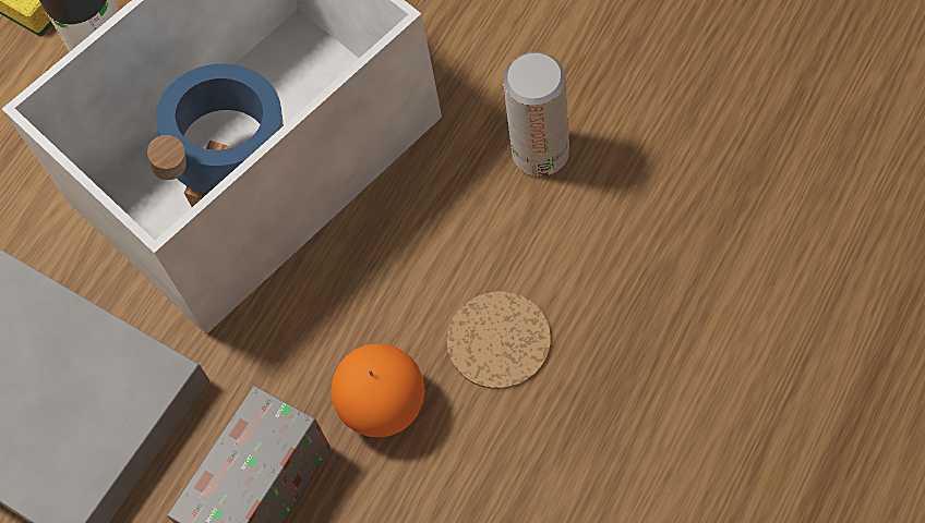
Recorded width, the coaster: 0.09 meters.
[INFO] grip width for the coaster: 0.09 meters
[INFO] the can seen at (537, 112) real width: 0.05 meters
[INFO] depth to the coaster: 1.33 meters
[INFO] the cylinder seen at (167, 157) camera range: 1.28 meters
